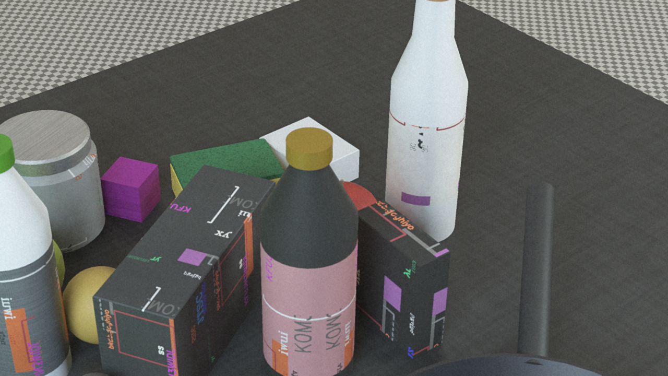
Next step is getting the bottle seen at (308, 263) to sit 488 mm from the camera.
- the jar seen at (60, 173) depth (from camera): 890 mm
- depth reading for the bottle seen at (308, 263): 741 mm
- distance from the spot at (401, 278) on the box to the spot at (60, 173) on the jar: 281 mm
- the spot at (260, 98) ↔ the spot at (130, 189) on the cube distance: 225 mm
